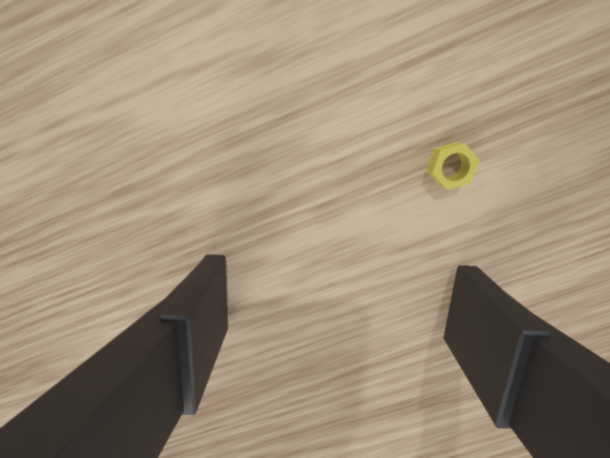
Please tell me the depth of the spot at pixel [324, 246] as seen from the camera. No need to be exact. Approximately 9 centimeters.
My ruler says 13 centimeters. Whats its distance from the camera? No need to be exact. 13 centimeters.
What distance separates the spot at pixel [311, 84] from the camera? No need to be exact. Approximately 11 centimeters.
